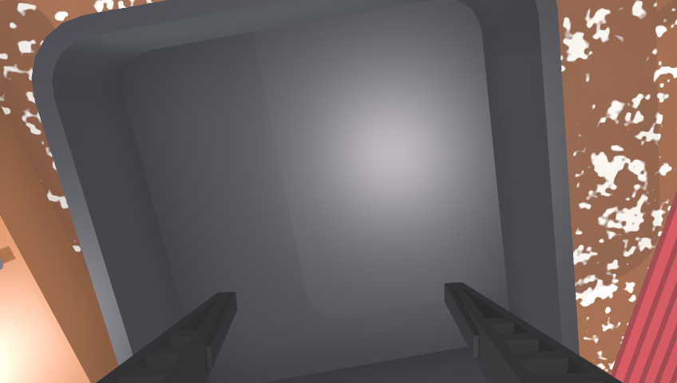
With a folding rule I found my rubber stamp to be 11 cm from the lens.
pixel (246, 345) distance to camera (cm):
28
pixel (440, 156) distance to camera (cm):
26
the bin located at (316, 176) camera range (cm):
26
